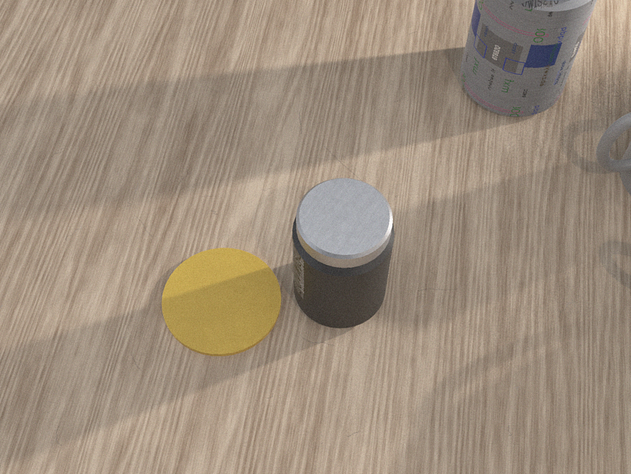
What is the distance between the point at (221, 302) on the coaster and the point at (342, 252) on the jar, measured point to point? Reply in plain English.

Straight line: 13.2 cm.

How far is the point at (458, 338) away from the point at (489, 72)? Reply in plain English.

Estimated: 22.1 cm.

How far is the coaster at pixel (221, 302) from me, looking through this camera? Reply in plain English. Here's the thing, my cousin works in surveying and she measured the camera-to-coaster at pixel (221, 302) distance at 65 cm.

I'll go with the given 65 cm.

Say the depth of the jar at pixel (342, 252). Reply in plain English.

55.8 cm from the camera.

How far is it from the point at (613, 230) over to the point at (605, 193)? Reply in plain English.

I get 3.6 cm.

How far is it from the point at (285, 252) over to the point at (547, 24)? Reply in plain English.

26 cm

